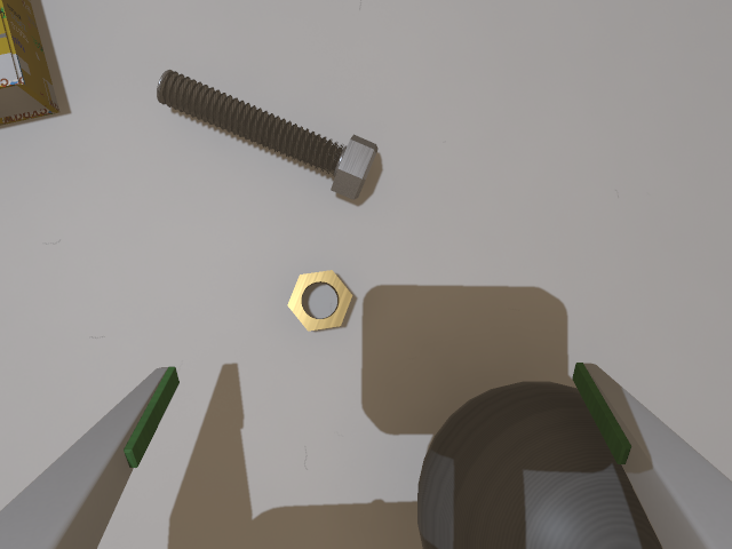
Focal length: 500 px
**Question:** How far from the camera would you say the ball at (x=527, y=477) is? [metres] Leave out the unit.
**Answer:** 0.117

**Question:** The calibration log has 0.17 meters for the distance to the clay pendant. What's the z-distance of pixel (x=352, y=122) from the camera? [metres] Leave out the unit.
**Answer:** 0.184

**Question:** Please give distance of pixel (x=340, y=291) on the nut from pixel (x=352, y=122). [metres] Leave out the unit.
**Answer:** 0.064

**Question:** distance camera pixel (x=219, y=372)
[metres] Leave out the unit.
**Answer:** 0.172

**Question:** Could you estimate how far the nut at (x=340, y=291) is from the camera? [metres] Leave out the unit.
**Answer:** 0.169

